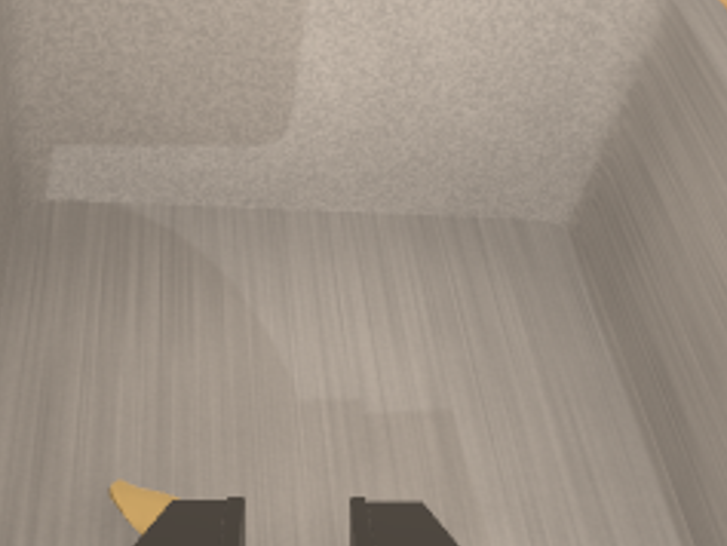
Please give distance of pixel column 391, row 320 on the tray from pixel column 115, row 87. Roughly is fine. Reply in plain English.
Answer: A string stretched from pixel column 391, row 320 on the tray to pixel column 115, row 87 would measure 5 centimeters.
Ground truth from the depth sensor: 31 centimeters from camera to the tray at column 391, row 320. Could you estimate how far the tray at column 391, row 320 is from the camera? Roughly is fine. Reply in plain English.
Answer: The depth of the tray at column 391, row 320 is 31 centimeters.
